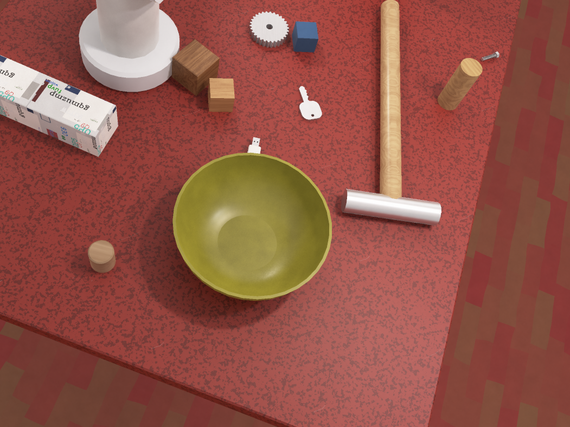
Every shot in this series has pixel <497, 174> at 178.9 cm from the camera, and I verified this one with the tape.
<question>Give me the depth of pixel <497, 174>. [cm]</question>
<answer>Using the given value, 178.9 cm.</answer>
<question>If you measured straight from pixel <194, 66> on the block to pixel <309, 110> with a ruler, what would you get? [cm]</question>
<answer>Straight line: 14.8 cm.</answer>
